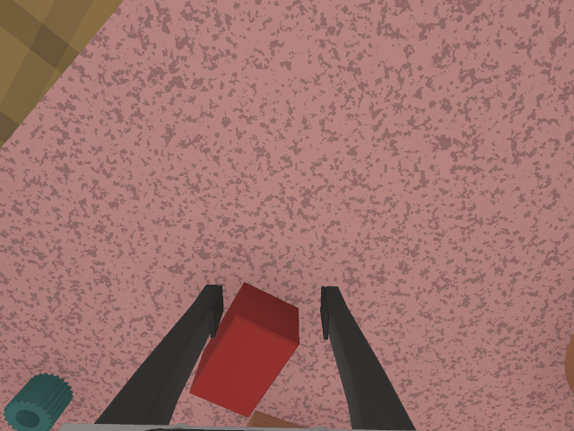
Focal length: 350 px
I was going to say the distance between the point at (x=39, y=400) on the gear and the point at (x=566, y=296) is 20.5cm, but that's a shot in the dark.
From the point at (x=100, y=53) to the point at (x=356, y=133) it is 11.5cm.
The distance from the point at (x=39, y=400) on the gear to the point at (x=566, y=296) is 28.9cm.
